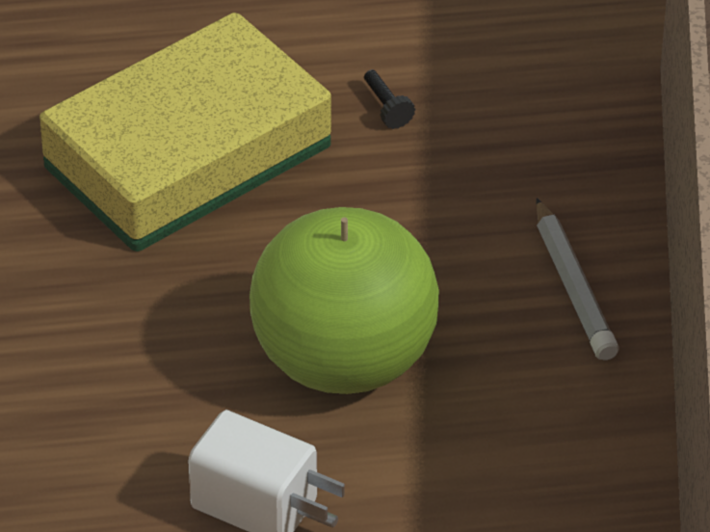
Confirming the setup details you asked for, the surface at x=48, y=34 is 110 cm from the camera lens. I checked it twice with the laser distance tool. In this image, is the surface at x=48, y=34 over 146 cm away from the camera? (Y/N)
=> N
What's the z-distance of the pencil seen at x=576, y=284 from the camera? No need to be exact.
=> 102 cm
